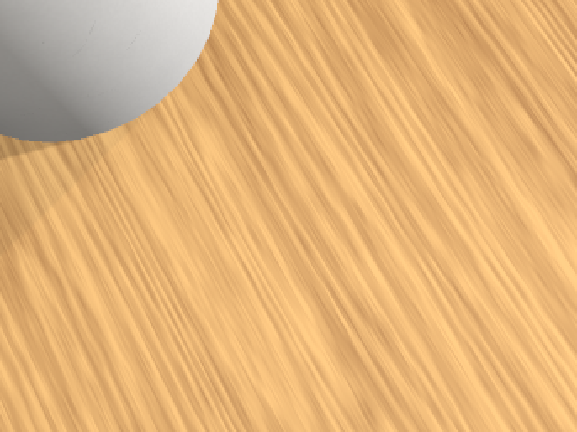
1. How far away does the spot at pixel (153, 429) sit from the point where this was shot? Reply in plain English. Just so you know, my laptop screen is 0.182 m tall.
Depth: 0.141 m.
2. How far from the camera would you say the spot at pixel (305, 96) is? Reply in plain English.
Somewhere near 0.157 m.
